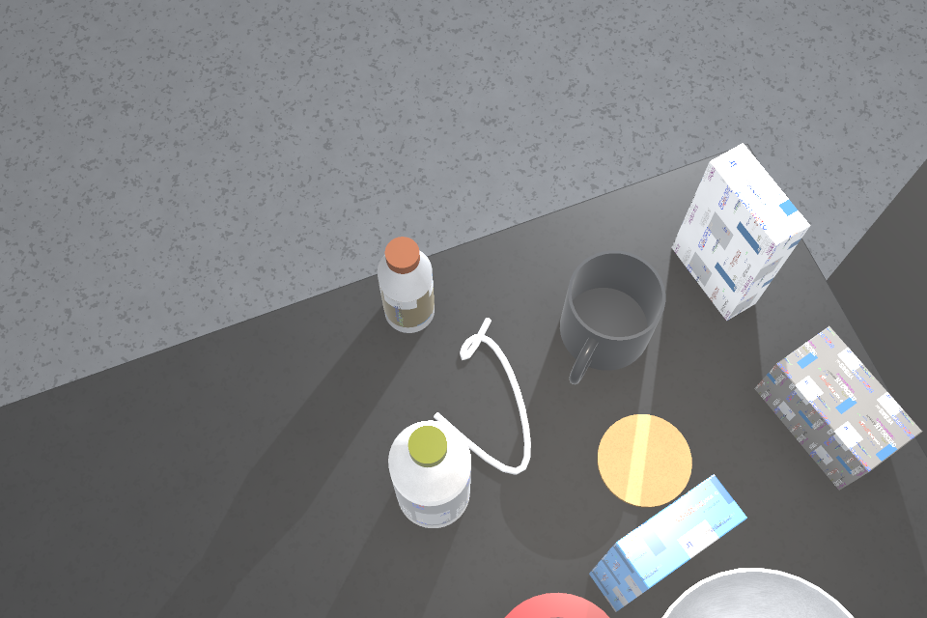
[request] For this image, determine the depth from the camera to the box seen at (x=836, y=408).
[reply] I'd estimate 0.891 m.
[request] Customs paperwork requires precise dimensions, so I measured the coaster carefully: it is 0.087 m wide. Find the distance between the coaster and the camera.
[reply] 0.947 m from the camera.
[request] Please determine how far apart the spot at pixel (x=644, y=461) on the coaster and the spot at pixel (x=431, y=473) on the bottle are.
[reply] Straight line: 0.246 m.
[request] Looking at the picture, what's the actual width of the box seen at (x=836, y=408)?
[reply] 0.118 m
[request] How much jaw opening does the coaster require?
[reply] The stated value is 0.087 m.
